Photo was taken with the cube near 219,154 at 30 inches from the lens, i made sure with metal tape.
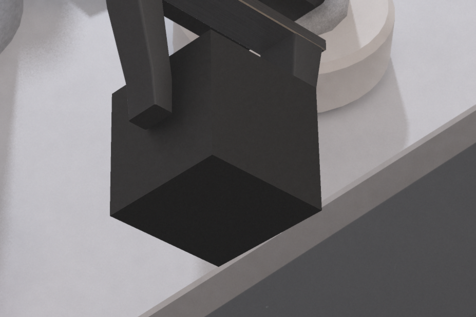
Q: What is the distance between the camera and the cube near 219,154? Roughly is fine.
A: No need to estimate: it's 30 inches.
